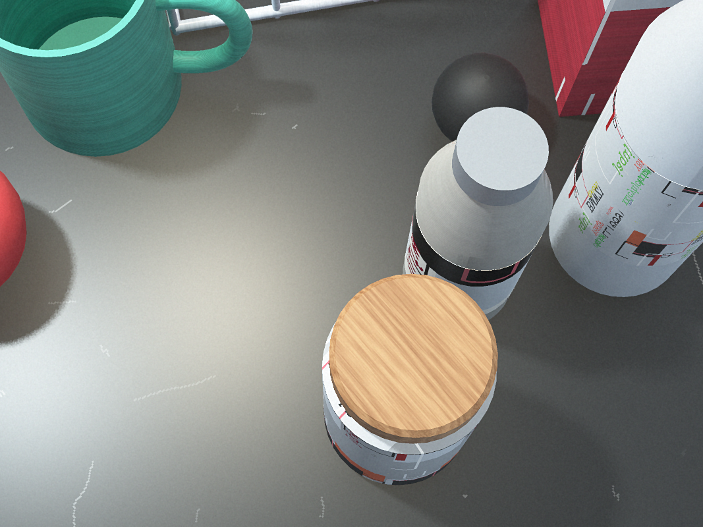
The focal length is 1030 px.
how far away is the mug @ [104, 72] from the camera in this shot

407 mm

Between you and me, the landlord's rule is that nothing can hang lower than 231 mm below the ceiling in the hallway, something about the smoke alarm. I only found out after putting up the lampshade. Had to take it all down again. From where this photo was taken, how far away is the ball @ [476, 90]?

437 mm

